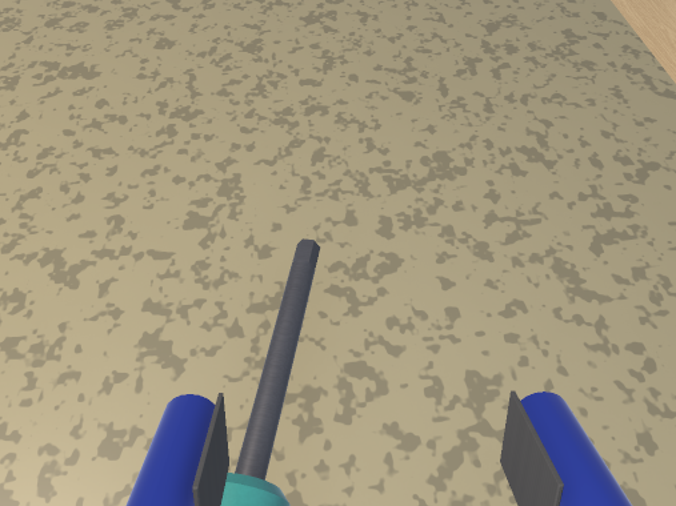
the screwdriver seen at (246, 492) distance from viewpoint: 13.2 cm
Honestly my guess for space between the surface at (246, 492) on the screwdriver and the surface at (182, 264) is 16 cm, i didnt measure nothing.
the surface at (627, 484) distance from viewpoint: 15.8 cm
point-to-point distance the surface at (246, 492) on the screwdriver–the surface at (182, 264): 9.6 cm
